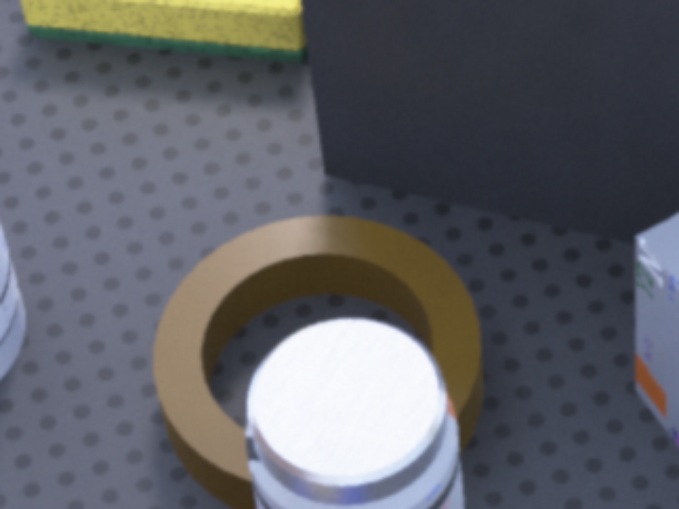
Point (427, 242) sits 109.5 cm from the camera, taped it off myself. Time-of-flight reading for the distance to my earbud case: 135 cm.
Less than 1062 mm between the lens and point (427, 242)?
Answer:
no
